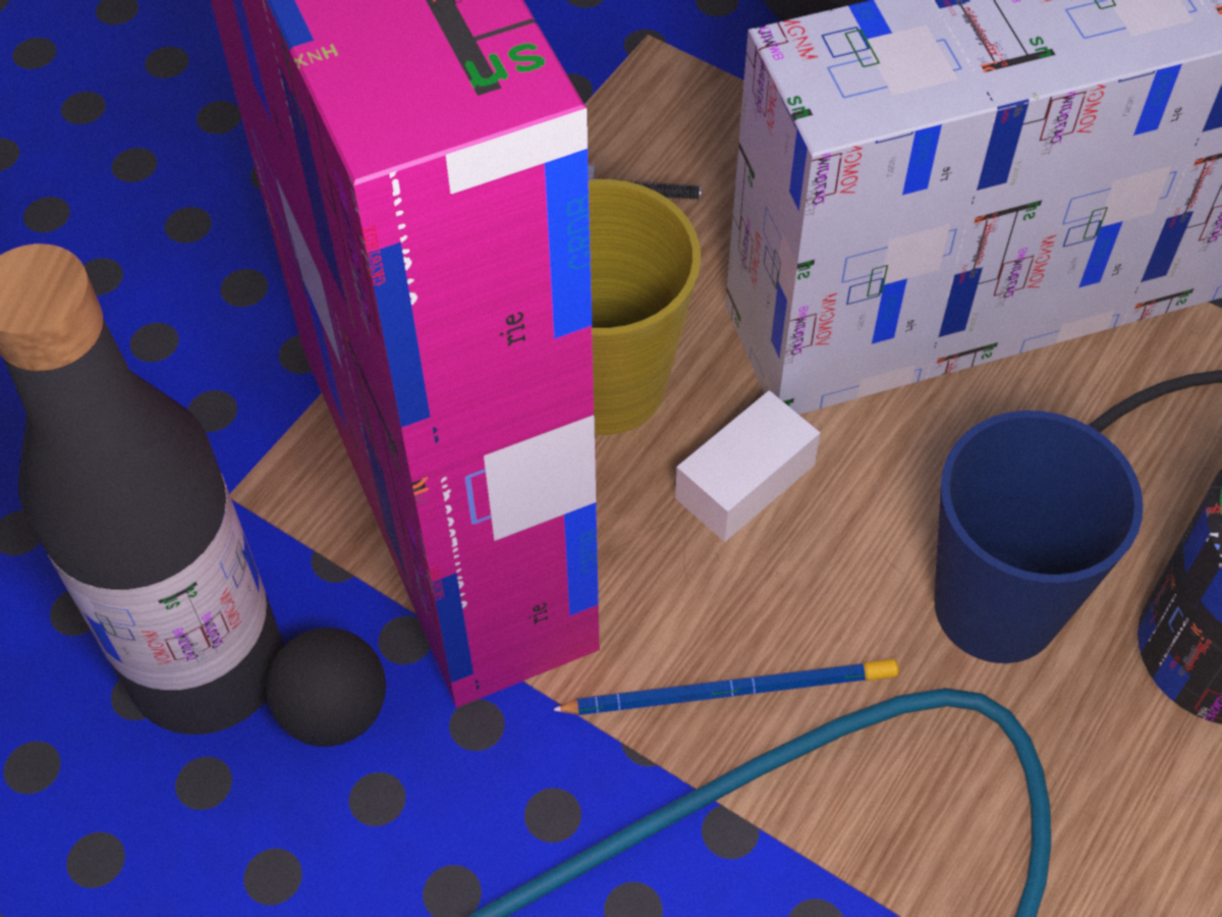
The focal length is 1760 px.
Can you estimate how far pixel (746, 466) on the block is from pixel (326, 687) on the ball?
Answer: 18.2 centimeters
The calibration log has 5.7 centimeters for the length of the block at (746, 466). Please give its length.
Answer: 5.7 centimeters
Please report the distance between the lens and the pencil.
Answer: 65.3 centimeters
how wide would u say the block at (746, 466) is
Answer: 3.5 centimeters
